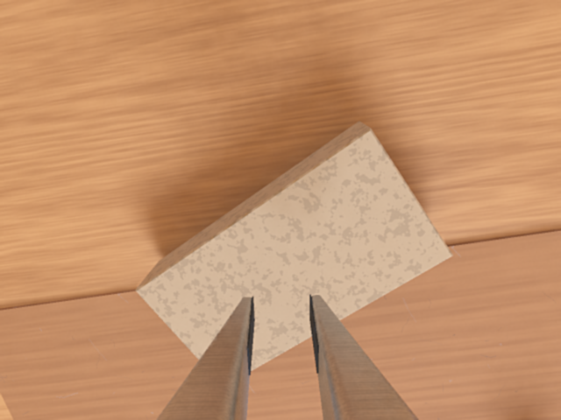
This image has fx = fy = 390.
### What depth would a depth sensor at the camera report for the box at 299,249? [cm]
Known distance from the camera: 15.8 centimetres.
15.8 cm

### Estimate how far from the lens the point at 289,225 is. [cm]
15.5 cm

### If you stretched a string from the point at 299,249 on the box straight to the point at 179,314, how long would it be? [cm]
6.2 cm

